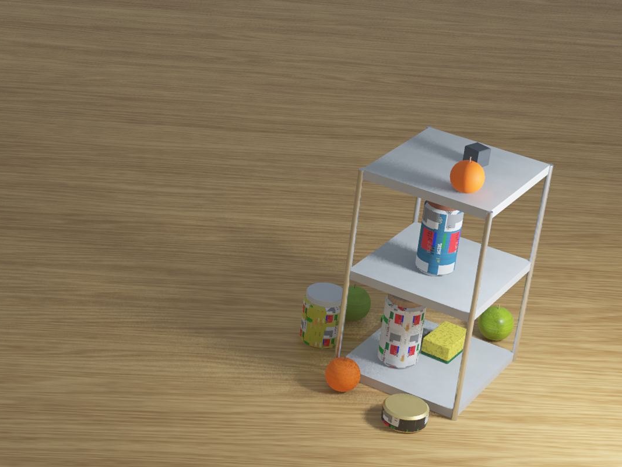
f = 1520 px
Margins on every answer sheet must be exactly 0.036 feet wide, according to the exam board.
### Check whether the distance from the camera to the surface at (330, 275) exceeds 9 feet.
Yes.

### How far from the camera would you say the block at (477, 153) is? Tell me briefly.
Maybe 9.1 feet.

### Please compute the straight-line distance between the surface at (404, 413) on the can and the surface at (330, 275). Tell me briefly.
That's roughly 1.9 feet.

